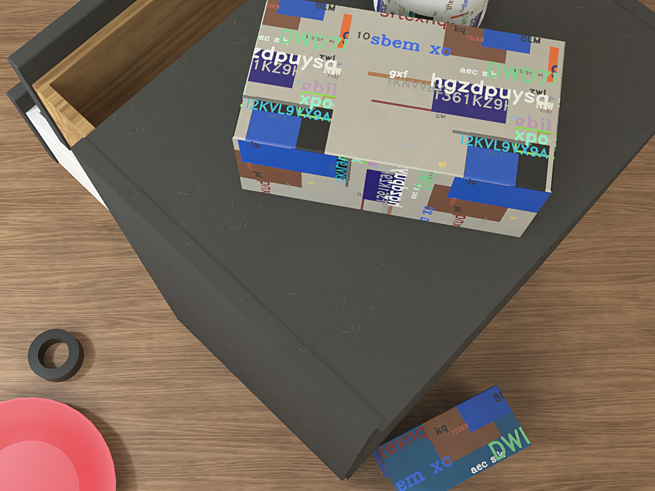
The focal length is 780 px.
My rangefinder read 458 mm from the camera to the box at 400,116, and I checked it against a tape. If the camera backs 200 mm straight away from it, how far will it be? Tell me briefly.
It works out to 658 mm.

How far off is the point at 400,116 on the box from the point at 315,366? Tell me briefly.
It comes to 159 mm.

